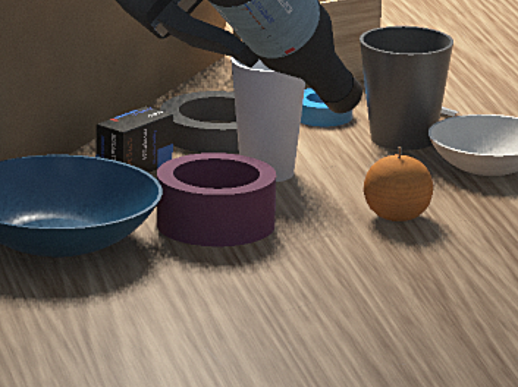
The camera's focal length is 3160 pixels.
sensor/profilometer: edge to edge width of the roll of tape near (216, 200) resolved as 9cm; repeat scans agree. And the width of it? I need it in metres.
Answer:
The stated value is 0.09 metres.
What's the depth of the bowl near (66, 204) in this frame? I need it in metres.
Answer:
That's 2.53 metres.
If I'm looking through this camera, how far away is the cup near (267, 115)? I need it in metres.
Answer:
The depth is 2.59 metres.
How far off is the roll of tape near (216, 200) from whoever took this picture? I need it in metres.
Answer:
That's 2.46 metres.
